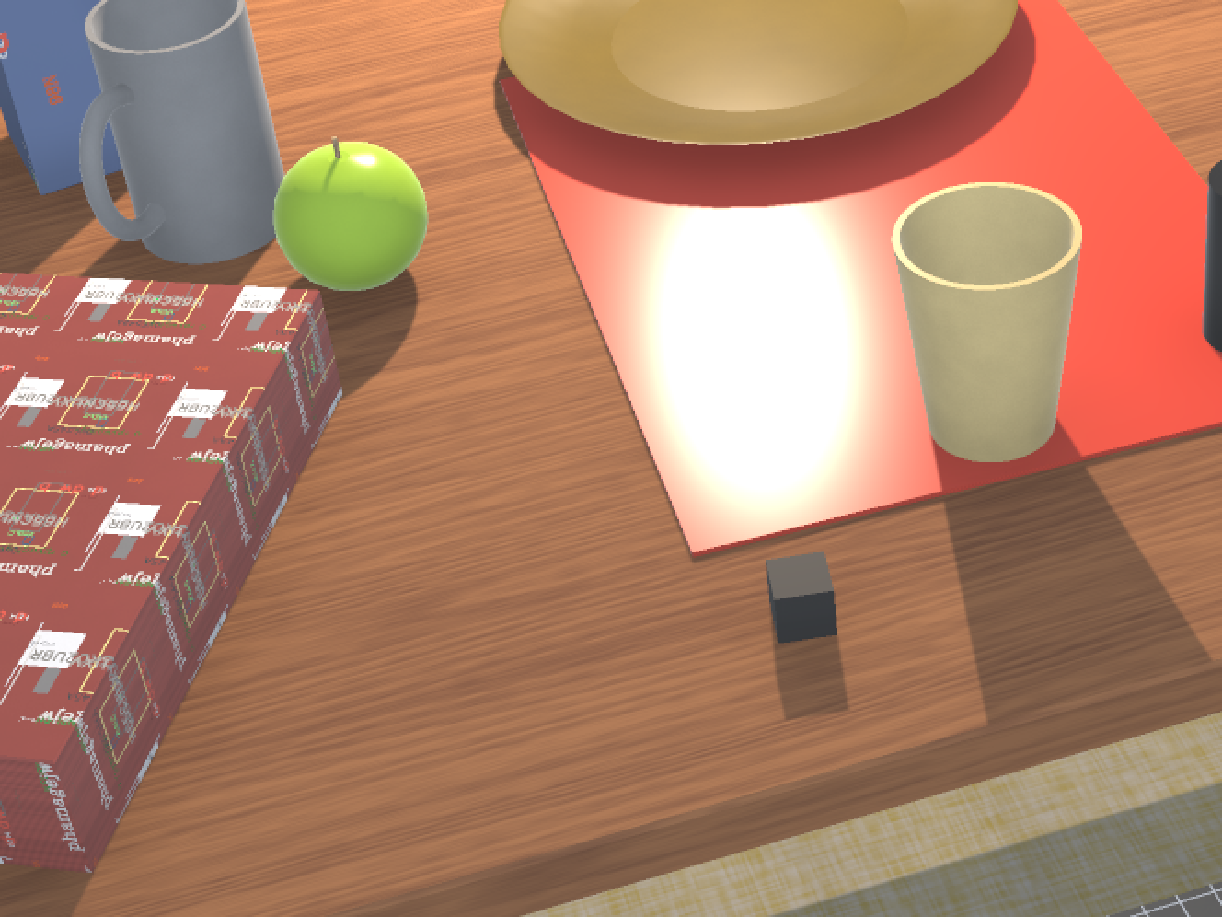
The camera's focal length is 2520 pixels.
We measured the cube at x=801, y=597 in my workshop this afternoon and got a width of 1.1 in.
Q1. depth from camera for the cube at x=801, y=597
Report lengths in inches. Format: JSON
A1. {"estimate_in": 43.1}

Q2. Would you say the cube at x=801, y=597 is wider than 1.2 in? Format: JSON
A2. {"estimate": false}

